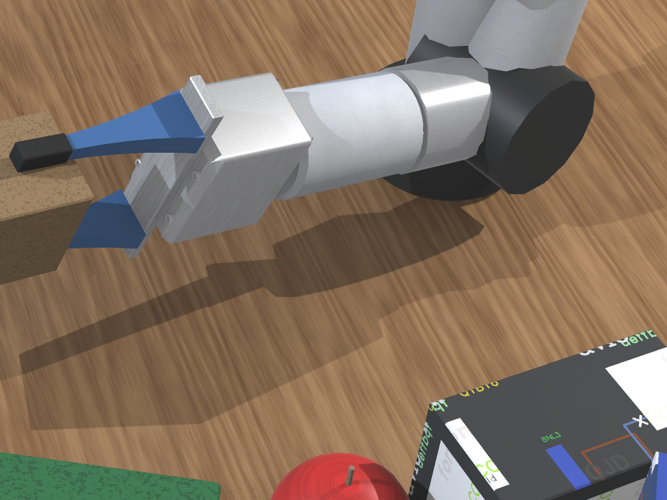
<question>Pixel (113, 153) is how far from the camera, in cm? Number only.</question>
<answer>77.4</answer>
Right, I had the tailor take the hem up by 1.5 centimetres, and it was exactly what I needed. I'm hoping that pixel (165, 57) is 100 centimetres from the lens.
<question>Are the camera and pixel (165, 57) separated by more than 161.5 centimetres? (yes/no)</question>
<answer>no</answer>
